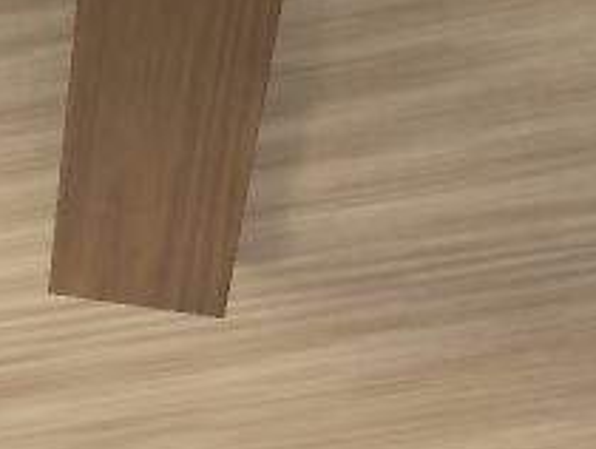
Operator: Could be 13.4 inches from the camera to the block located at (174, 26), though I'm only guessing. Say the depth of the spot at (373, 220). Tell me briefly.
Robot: Roughly 11.1 inches from the viewpoint.
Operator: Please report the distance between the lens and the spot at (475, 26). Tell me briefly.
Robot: Depth: 10.2 inches.
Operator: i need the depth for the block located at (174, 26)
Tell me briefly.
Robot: Depth: 8.7 inches.
